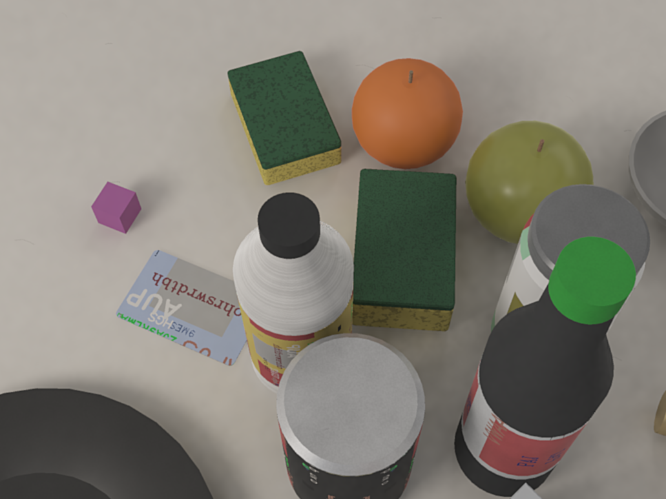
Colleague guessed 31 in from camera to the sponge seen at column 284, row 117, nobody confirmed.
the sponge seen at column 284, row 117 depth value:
25.6 in
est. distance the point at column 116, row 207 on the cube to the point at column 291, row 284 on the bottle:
8 in
